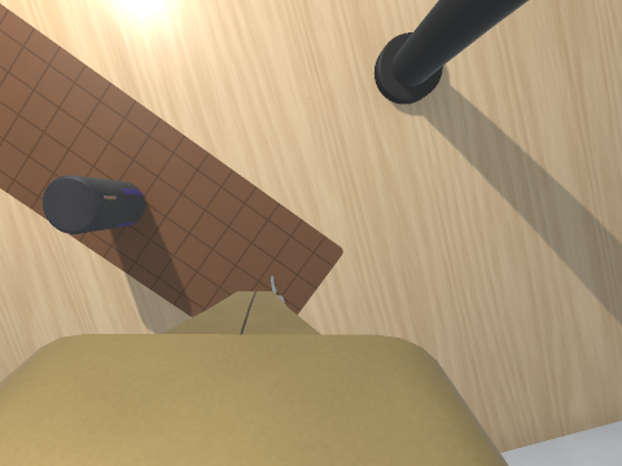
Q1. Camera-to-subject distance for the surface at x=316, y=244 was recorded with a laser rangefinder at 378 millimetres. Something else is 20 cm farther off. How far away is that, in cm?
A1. That would be 57.8 cm.

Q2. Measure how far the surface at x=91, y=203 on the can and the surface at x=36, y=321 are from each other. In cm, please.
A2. Straight line: 21.6 cm.

